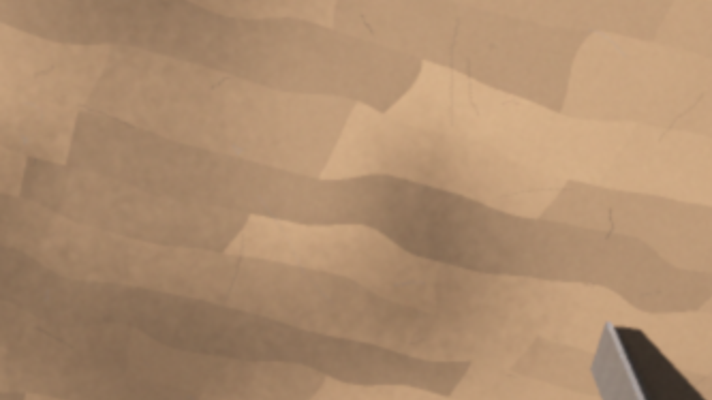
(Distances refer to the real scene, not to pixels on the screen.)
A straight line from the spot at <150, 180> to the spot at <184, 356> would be 6.5 centimeters long.
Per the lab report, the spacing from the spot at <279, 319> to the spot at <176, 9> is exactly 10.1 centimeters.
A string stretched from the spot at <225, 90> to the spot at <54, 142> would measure 4.6 centimeters.
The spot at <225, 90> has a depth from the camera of 21.6 centimeters.
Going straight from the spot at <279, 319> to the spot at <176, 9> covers 10.1 centimeters.
